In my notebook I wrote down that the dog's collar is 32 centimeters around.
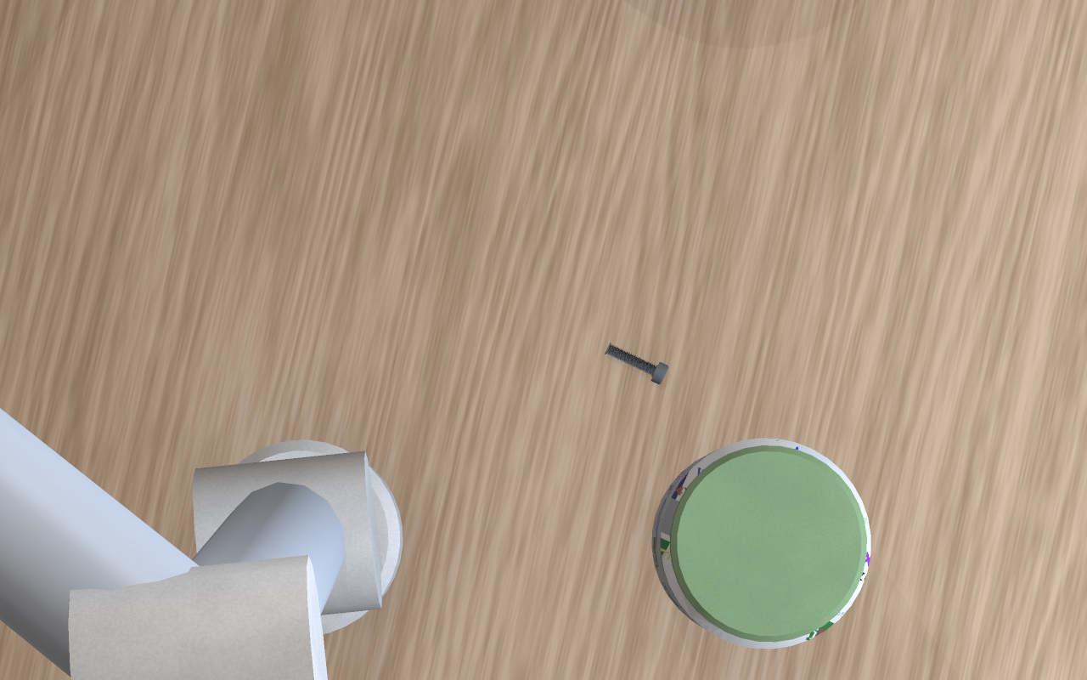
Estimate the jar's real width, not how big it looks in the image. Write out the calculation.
Distance from the camera ~ 129.6 cm
Edges: (670, 486), (855, 597)
Span in pixels = sqrt((855 - 670)**2 + (597 - 486)**2) = 216 px
Focal length ~ 3900 px
True span = distance from the camera * span in pixels / focal length = 129.6 * 216 / 3900 = 7.2 cm
